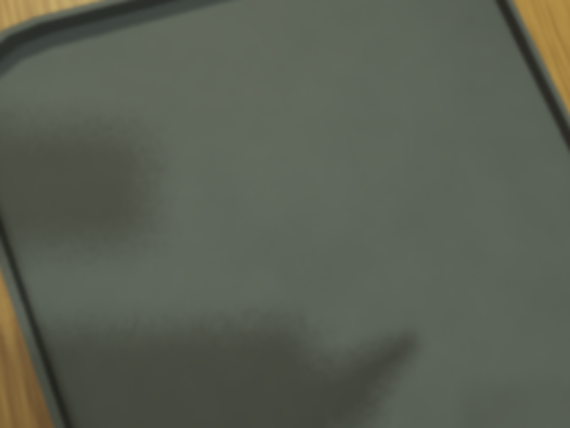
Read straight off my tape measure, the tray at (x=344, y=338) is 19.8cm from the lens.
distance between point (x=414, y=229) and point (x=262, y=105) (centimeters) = 6.7
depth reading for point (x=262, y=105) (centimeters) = 21.7
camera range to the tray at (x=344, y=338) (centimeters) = 19.8
